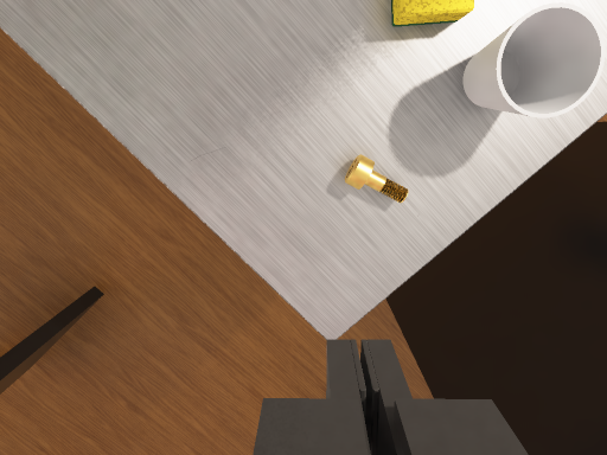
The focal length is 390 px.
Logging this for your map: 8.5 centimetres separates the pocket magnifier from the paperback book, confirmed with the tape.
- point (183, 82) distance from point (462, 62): 26.1 centimetres
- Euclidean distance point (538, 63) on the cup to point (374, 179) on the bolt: 16.9 centimetres
